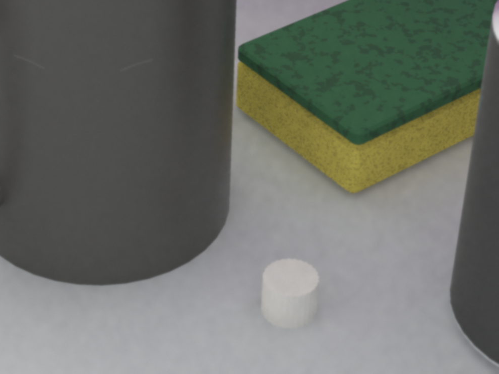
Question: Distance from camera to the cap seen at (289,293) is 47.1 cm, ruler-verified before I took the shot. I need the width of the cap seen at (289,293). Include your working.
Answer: Distance from the camera = 47.1 cm (given)
Endpoints: (262, 291), (317, 295)
Span in pixels = √((317 - 262)² + (295 - 291)²) = 55 px
Focal length ≈ 1540 px
Real span = distance from the camera × span in pixels / focal length = 47.1 × 55 / 1540 = 1.7 cm
